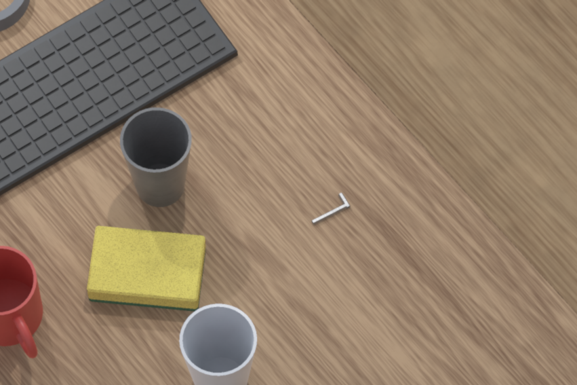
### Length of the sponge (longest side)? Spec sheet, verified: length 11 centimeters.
It's 11 centimeters long.

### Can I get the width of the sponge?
8 centimeters

